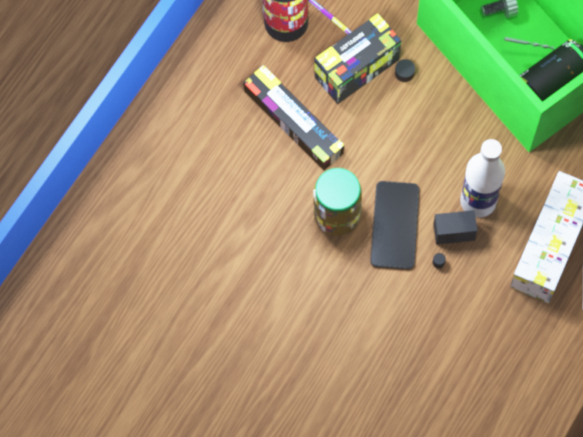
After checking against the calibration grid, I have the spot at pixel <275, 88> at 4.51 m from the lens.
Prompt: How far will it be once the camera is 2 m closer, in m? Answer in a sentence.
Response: That would be 2.51 m.

